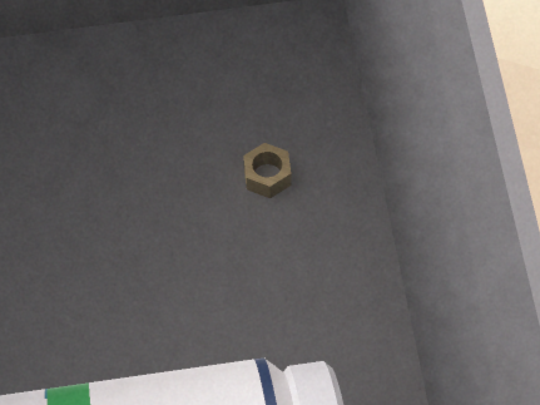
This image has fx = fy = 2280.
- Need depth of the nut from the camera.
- 32 in
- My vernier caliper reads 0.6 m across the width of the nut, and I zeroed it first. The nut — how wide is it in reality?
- About 0.6 in, going by the photo. Is 0.6 m a typo?
